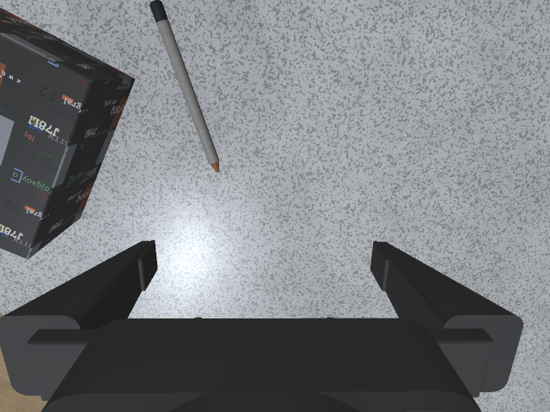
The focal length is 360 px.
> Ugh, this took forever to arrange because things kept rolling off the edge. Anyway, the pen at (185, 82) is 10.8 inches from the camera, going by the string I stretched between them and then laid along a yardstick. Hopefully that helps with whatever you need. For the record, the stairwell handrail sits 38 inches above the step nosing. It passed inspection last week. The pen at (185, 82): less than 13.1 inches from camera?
yep
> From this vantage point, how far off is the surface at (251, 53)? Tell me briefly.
The depth is 10.9 inches.
